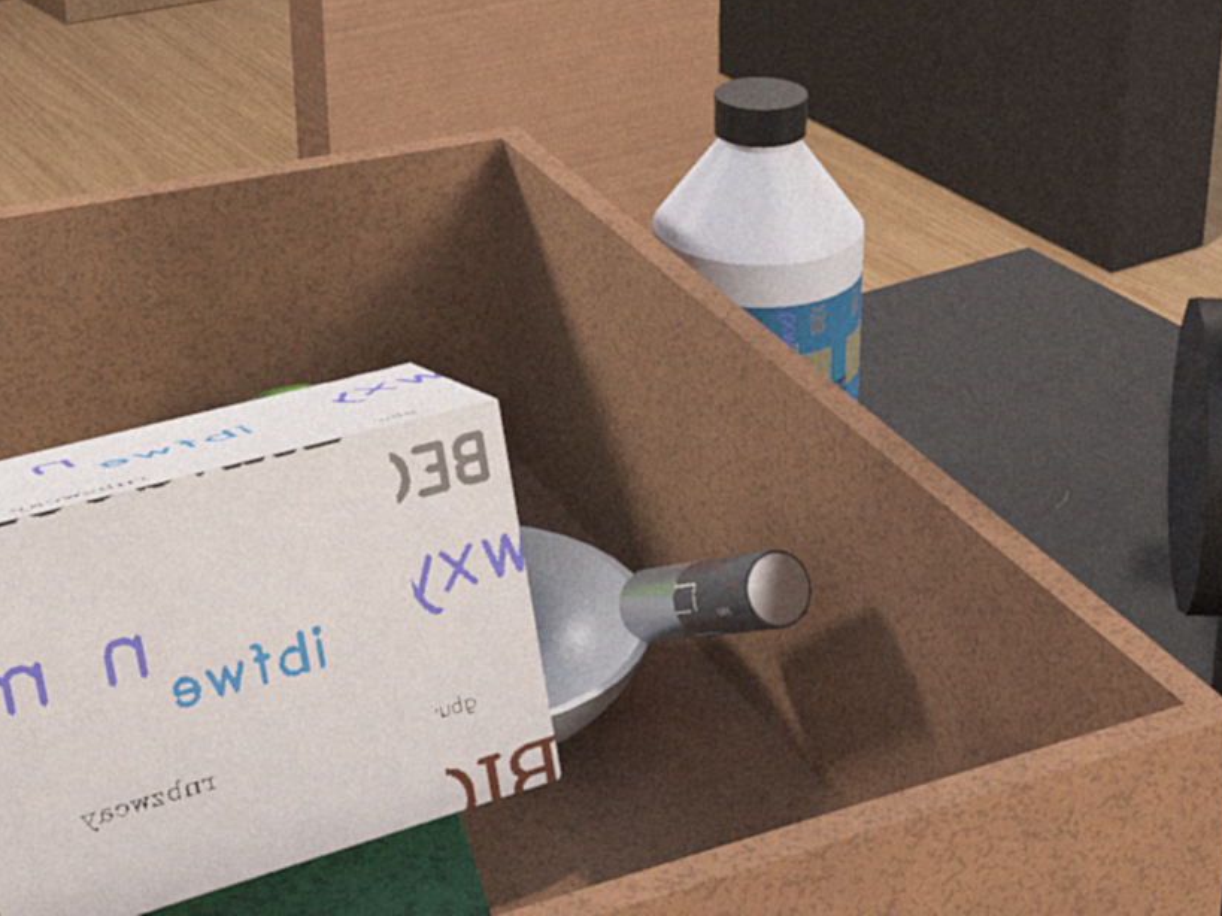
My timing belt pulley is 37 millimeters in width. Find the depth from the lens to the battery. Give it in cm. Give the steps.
True size ≈ 2.0 cm
Edge pixels: (710, 559), (720, 635)
Size in the image = sqrt((720 - 710)^2 + (635 - 559)^2) = 77 px
Focal length ≈ 2630 px
Distance = focal length * true size / size in the image = 2630 * 2.0 / 77 = 68.3 cm
